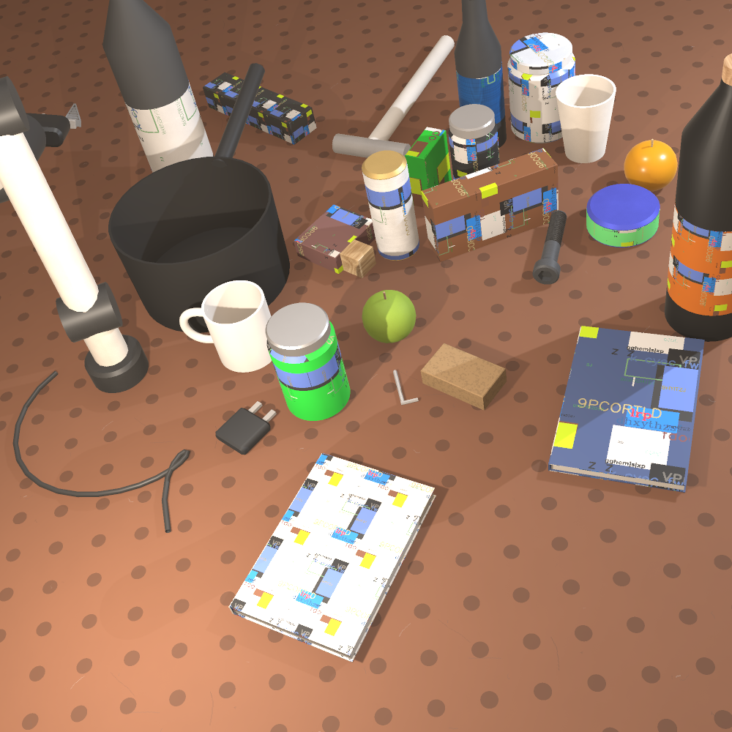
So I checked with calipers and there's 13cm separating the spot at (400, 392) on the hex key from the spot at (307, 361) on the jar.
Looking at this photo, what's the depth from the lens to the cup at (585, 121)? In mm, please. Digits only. 1212
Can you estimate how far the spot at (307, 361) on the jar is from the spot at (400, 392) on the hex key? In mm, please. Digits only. 130
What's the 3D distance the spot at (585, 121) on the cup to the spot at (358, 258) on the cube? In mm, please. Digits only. 339
